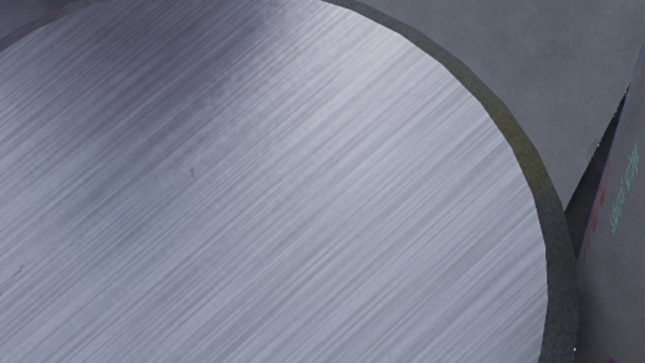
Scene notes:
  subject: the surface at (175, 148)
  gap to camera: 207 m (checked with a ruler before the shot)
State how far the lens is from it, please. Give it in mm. That 207 m doesn't fit this picture. I'd estimate 207 millimetres.
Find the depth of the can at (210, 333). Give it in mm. Approx. 196 millimetres
